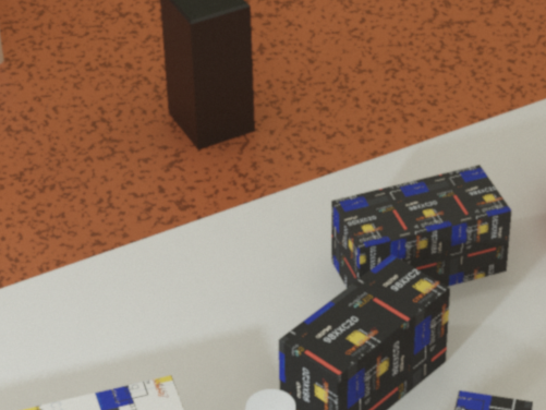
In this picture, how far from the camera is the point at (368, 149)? 2.97 m.
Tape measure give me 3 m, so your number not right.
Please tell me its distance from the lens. 3 m.
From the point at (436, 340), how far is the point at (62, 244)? 1.48 m.
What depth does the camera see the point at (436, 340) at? 1.43 m.
